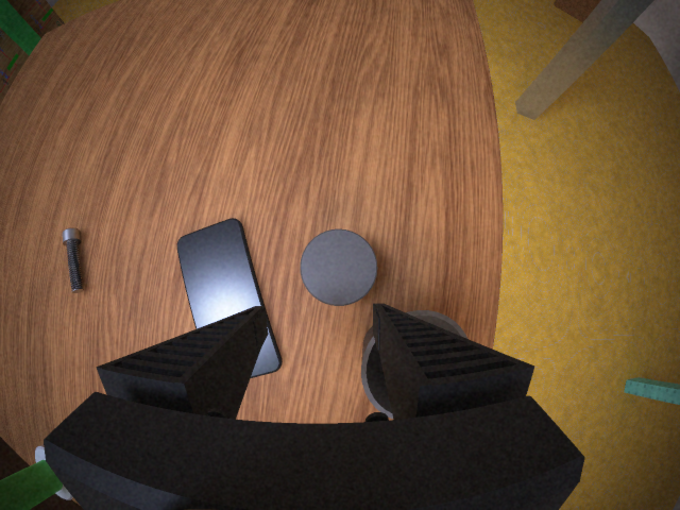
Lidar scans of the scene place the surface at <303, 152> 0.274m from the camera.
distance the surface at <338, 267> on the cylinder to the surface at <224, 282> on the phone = 0.107m
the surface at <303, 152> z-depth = 0.274m
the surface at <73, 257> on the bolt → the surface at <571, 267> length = 1.676m
